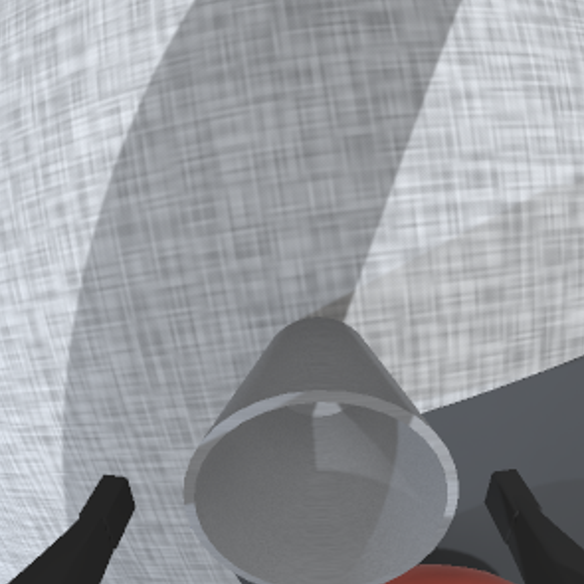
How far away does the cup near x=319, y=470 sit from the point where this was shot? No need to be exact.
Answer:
Estimated at 0.16 m.
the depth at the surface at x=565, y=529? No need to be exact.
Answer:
About 0.22 m.
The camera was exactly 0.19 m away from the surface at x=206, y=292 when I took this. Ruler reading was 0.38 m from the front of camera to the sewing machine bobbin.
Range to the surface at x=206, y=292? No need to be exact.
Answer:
That's given as 0.19 m.
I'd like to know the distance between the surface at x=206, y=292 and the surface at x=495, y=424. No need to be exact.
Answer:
I get 0.16 m.
